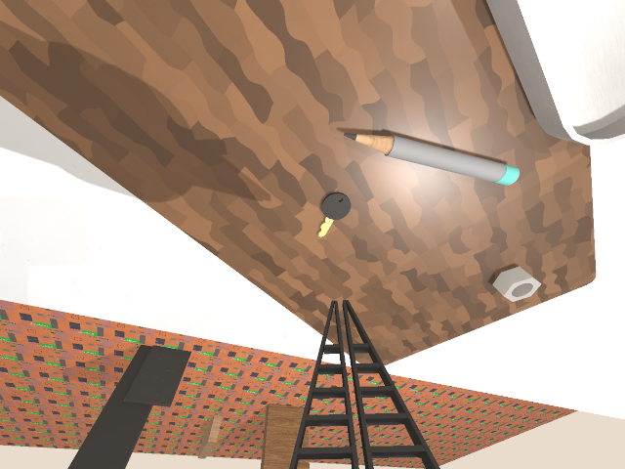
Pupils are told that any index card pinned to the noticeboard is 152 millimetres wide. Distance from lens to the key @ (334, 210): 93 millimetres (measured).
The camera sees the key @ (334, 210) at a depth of 93 millimetres.
